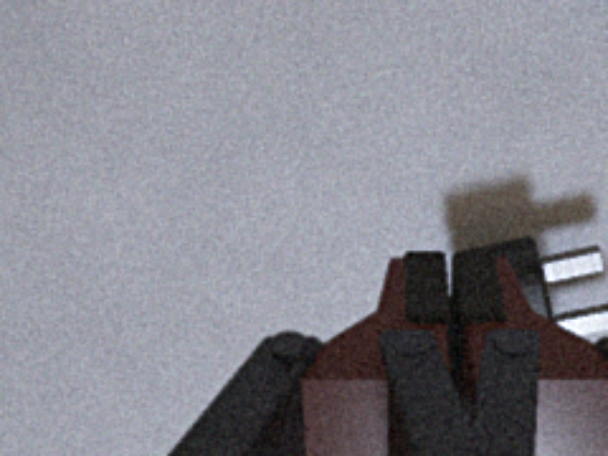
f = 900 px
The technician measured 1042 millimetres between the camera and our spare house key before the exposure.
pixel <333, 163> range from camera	252 millimetres.
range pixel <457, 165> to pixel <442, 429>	158 millimetres.
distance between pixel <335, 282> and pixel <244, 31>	83 millimetres.
